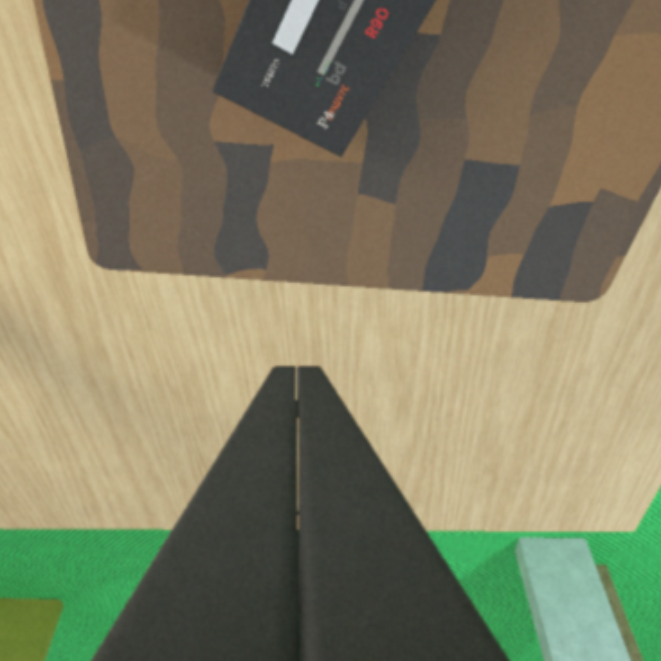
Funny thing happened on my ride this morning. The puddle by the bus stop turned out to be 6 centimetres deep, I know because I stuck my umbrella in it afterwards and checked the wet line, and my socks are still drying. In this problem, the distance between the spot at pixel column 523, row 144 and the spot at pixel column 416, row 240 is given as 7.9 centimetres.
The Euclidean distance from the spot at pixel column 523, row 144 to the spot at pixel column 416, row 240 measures 7.9 centimetres.
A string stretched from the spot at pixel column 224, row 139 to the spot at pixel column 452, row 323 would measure 19.7 centimetres.
